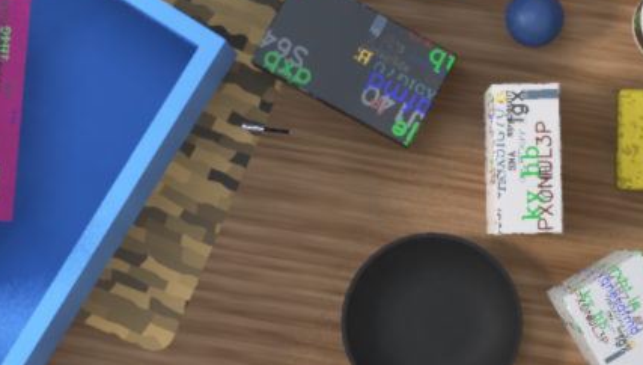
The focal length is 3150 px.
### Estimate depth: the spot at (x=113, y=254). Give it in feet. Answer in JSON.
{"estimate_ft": 7}

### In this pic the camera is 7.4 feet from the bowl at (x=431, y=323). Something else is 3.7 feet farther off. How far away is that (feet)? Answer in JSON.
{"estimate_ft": 11.1}

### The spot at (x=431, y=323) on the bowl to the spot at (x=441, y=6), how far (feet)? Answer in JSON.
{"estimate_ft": 0.7}

